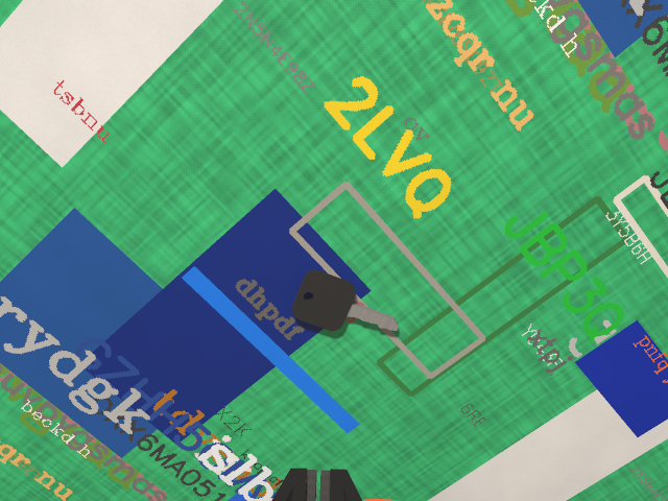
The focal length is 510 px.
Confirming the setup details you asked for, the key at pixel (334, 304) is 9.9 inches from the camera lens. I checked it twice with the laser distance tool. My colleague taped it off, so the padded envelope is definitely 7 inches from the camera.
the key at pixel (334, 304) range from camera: 9.9 inches.
